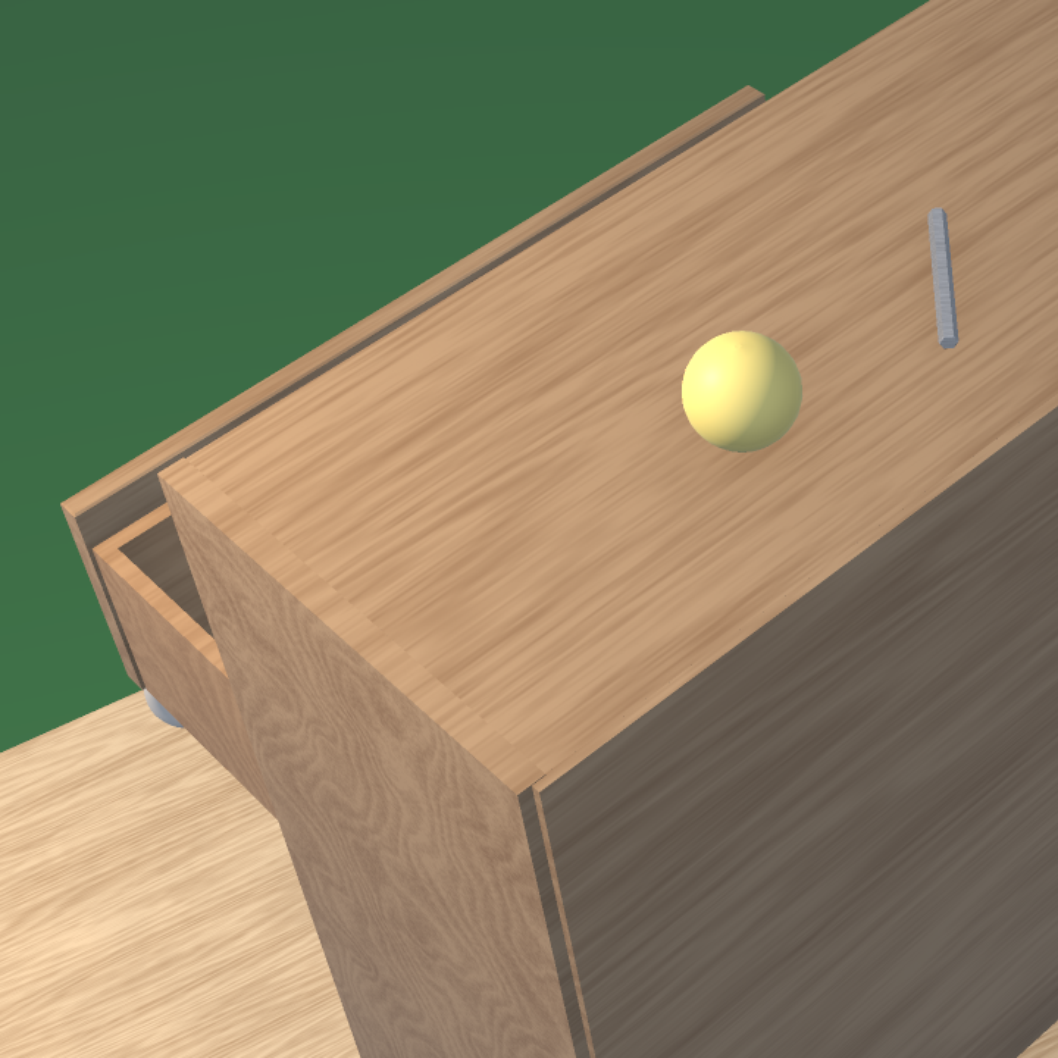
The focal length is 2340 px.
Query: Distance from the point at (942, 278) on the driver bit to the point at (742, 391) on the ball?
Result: ~4.4 inches.
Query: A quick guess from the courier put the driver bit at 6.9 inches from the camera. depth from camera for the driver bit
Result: ~32.4 inches.
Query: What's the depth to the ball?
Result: ~29.6 inches.
